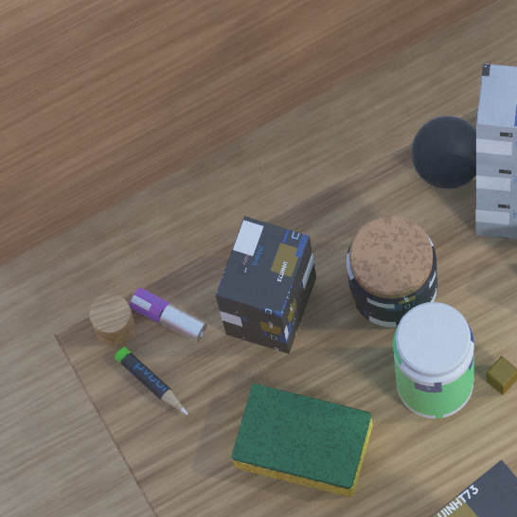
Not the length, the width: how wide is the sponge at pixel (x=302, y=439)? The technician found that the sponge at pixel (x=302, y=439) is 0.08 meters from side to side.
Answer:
0.08 meters
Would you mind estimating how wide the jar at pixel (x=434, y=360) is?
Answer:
0.07 meters
